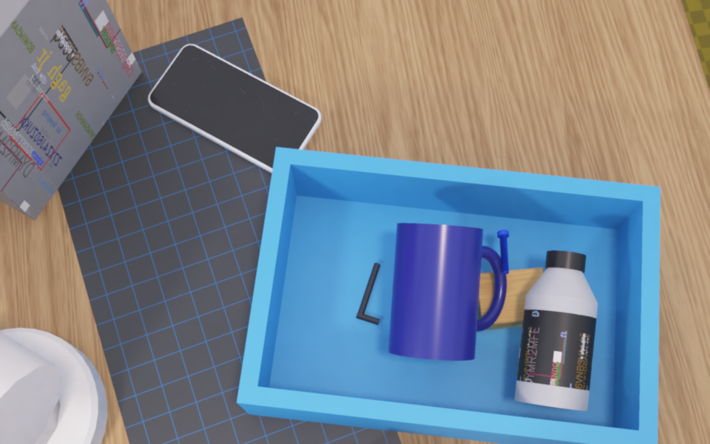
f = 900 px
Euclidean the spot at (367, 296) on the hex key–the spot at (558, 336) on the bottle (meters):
0.162
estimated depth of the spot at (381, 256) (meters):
0.757
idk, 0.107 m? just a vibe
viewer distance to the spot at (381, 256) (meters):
0.757
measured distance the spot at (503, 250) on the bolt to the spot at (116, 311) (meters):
0.321
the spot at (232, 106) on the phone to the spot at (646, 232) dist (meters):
0.364
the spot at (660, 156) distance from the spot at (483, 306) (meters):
0.217
